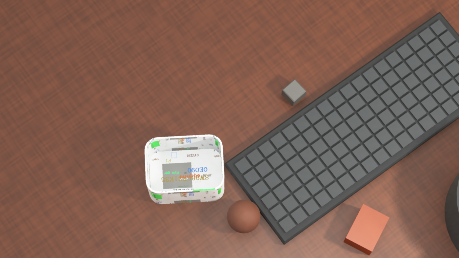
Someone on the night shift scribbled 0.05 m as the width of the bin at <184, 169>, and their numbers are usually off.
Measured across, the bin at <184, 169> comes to 0.1 m.
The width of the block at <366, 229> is 0.04 m.
